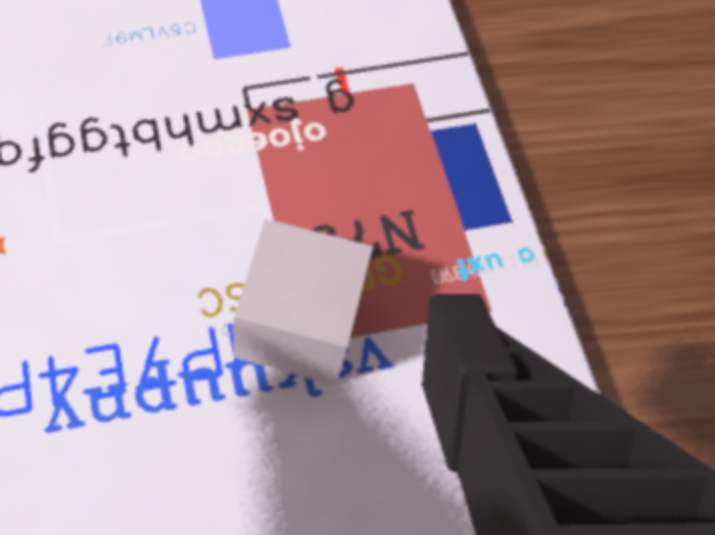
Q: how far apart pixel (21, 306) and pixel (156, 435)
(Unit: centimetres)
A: around 4.7 centimetres
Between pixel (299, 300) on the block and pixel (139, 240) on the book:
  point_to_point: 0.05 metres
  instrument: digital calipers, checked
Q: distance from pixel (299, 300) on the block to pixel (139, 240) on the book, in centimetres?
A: 5 centimetres
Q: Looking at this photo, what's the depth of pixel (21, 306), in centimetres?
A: around 21.1 centimetres
